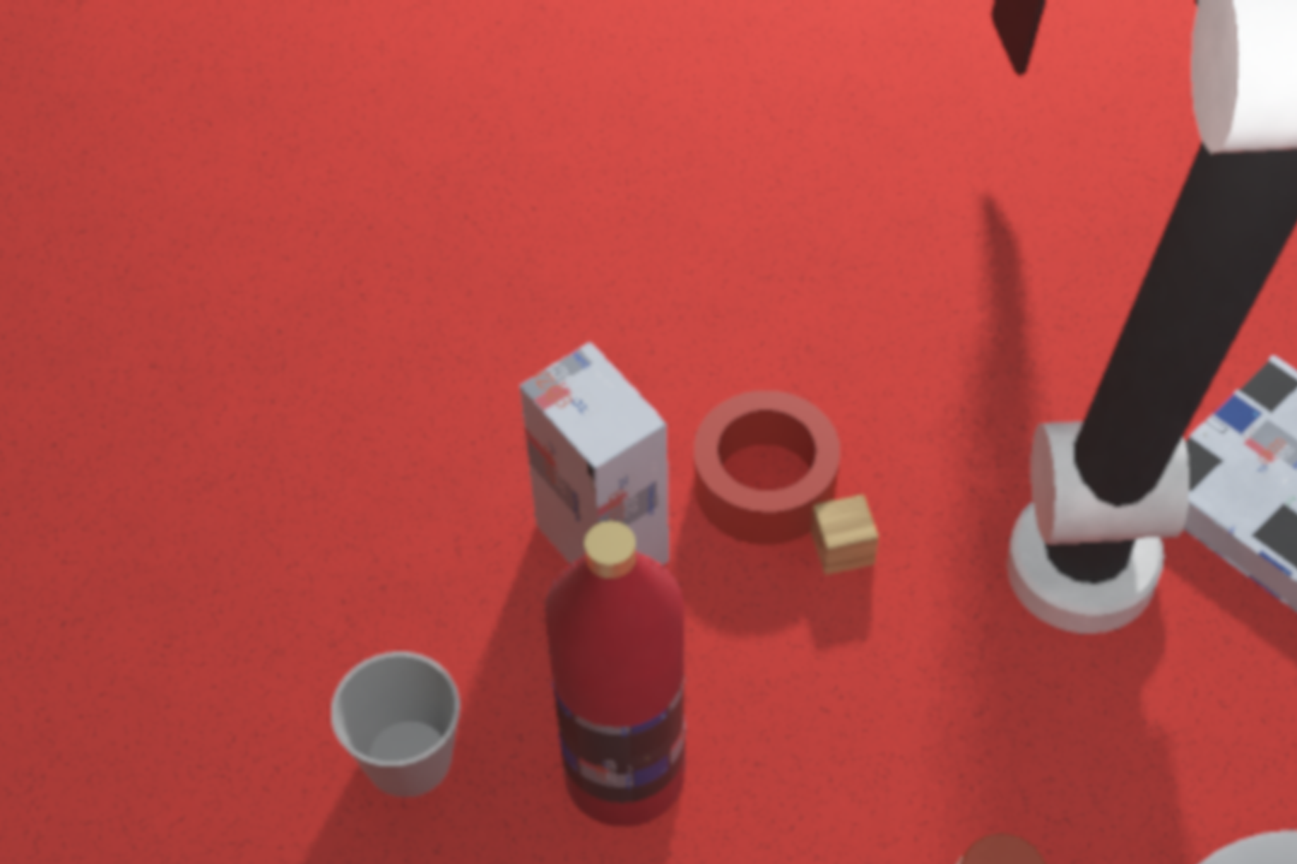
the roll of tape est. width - 0.4 feet
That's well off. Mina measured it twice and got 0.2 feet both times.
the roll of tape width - 0.2 feet
